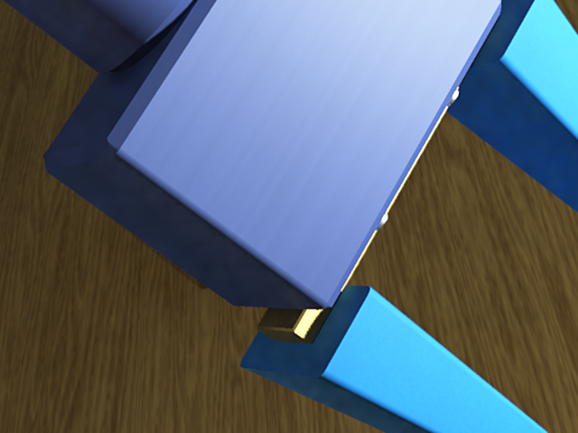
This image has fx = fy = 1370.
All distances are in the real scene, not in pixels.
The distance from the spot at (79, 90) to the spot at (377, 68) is 347 cm.
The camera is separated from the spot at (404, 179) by 30 cm.
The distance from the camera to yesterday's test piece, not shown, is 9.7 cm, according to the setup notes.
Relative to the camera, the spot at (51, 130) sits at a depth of 359 cm.
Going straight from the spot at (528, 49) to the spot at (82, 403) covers 240 cm.
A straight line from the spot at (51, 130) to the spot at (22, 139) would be 9 cm long.
